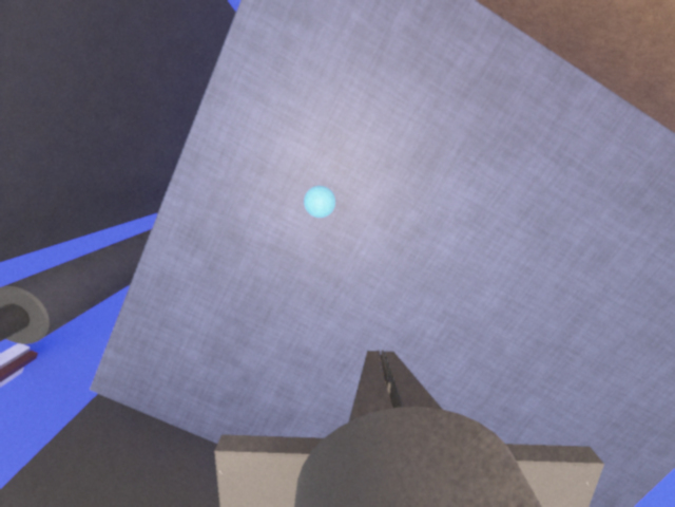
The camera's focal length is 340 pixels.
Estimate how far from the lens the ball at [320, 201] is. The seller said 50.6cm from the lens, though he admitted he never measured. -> 40.2cm
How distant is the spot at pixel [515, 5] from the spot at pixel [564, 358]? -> 72.3cm
